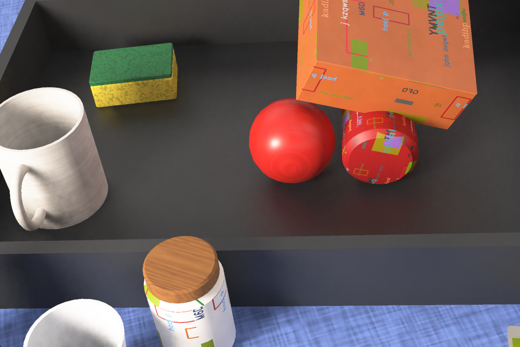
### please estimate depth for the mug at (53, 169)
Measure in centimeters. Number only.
79.4

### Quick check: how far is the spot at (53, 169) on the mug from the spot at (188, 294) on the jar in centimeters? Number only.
21.9

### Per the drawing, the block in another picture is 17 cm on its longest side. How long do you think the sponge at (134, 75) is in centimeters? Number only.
9.7

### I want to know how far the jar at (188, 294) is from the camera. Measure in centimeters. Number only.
64.9

